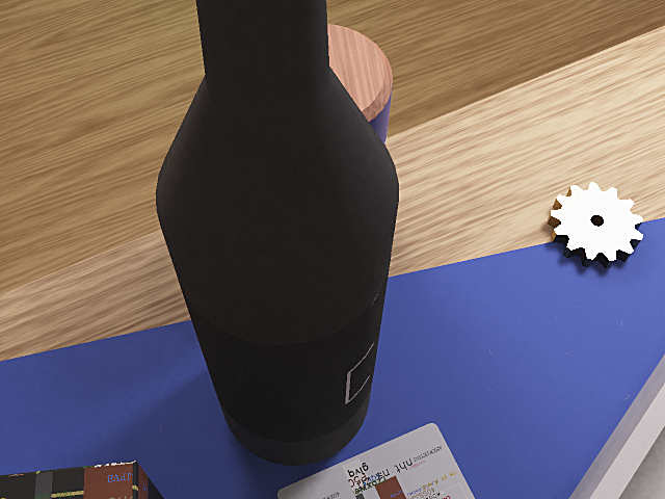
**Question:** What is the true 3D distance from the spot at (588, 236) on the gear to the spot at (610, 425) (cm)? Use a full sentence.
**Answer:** From the spot at (588, 236) on the gear to the spot at (610, 425) it is 10.5 cm.

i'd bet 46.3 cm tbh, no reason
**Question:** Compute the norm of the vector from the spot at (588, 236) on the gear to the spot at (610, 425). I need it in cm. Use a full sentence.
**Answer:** Between the spot at (588, 236) on the gear and the spot at (610, 425), the distance is 10.5 cm.

